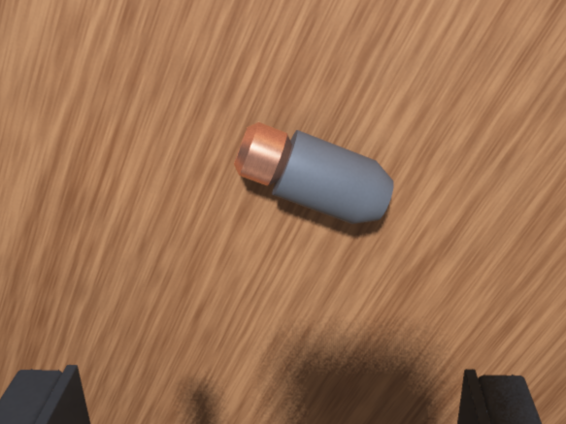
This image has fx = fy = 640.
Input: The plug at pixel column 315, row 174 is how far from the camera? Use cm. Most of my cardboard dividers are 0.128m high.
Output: 18.3
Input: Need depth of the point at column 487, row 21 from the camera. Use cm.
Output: 17.7
